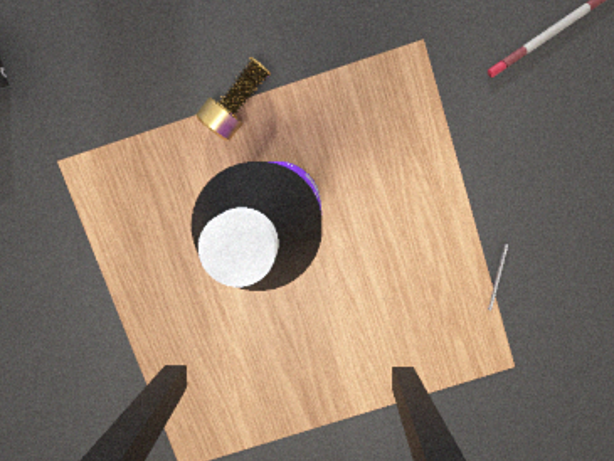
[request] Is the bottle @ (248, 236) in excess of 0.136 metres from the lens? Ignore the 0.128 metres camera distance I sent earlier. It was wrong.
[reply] yes
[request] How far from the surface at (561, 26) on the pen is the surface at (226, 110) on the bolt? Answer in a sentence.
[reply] Measured point to point, the surface at (226, 110) on the bolt and the surface at (561, 26) on the pen are 0.262 metres apart.
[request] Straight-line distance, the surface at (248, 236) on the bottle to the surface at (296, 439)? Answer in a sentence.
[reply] The surface at (248, 236) on the bottle and the surface at (296, 439) are 0.285 metres apart.
